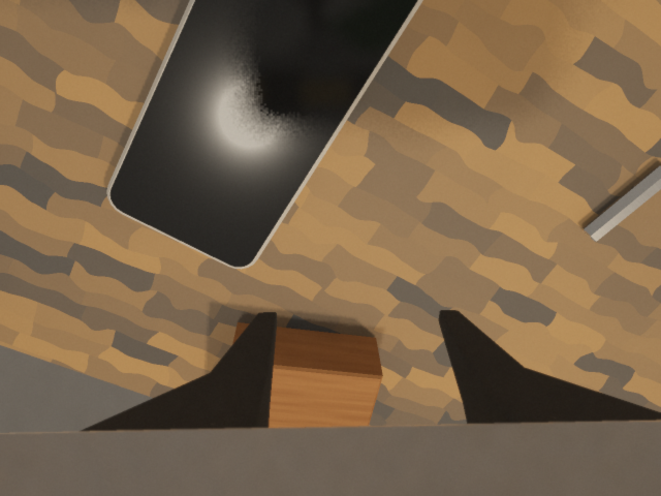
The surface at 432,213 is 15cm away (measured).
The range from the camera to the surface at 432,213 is 15cm.
